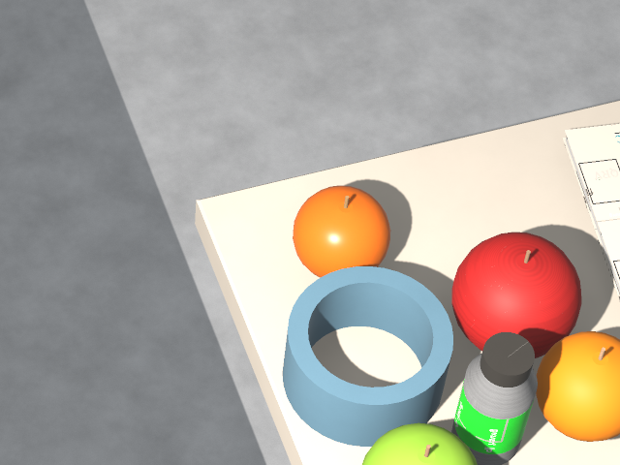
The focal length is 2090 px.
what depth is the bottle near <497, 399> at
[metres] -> 1.2
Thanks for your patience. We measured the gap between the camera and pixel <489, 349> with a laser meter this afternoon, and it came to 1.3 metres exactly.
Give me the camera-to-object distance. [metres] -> 1.3
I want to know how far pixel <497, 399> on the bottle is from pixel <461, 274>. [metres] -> 0.1
